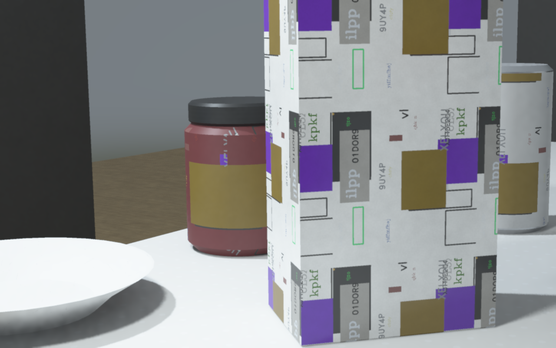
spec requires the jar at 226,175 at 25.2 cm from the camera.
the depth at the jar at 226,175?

I'd say 58.7 cm.

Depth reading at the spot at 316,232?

It's 42 cm away.

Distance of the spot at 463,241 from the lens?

Close to 43.9 cm.

